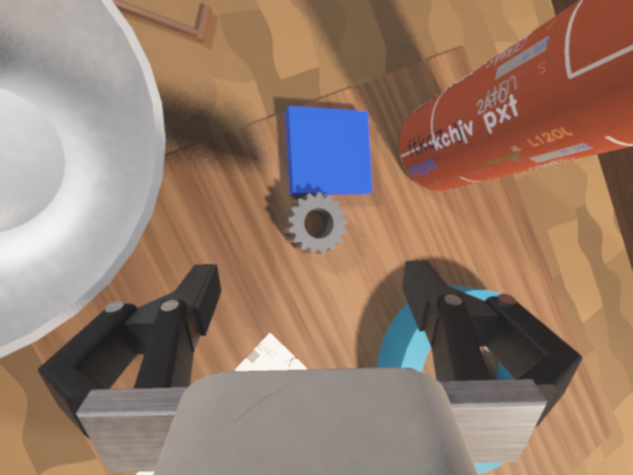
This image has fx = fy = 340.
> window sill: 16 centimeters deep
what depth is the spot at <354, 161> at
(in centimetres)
Around 18.7 centimeters.
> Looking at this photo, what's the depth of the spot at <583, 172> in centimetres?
25.3 centimeters.
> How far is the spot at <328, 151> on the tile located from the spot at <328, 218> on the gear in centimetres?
That's roughly 3.6 centimeters.
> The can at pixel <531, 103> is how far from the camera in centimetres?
11.9 centimeters or so.
